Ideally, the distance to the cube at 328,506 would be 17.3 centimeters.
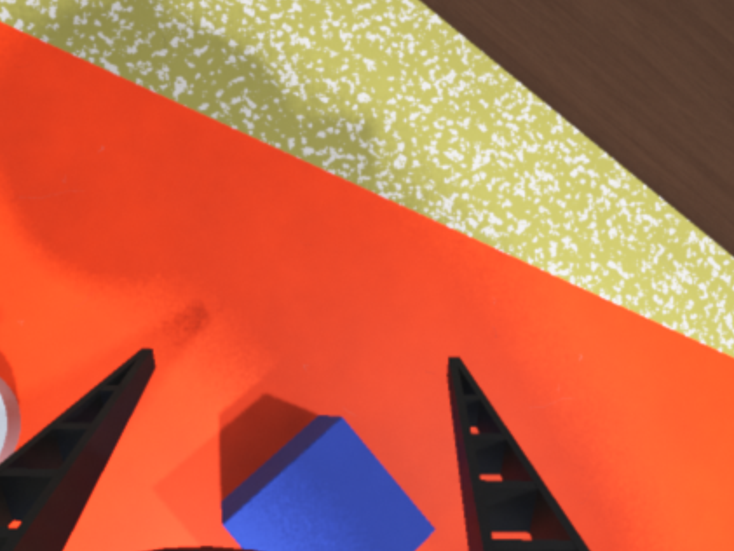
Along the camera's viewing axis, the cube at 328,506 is 23.4 centimeters out.
